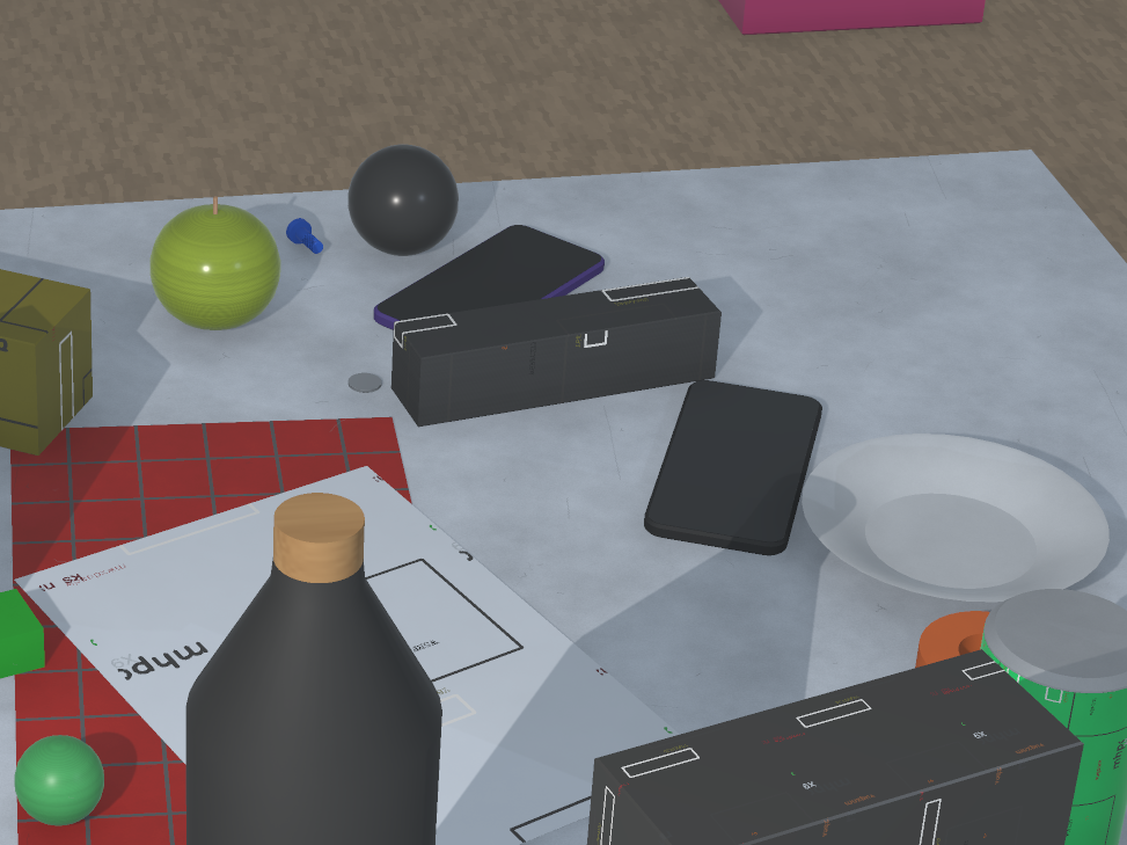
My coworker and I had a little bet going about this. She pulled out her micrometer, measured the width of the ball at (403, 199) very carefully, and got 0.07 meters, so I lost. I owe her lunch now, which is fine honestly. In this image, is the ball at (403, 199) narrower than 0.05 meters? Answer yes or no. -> No
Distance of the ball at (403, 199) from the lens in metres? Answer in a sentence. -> The depth is 1.86 meters.
